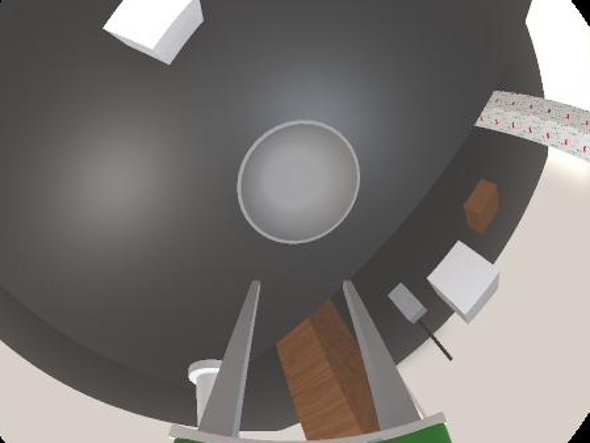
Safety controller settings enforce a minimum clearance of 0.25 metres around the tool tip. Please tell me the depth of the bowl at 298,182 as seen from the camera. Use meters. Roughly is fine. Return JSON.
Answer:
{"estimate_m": 0.22}
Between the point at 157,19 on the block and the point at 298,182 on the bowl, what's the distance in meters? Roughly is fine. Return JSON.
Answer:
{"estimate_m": 0.19}
